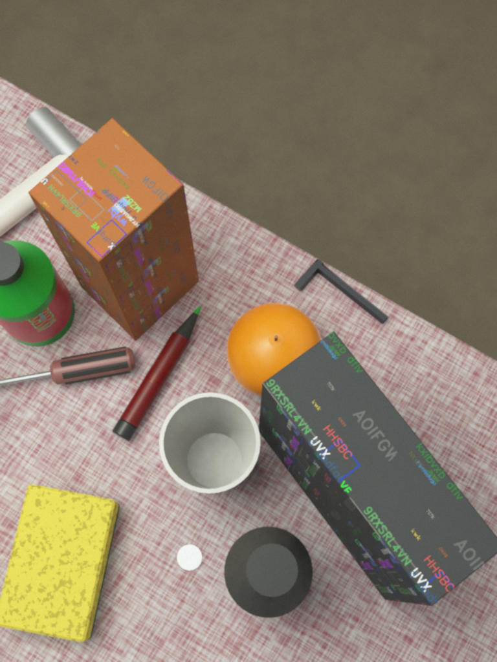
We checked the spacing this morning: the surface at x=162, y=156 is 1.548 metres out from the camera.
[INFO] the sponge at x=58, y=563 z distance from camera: 0.701 metres
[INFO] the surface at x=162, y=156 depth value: 1.548 metres
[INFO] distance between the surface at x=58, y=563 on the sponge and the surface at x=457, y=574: 0.308 metres
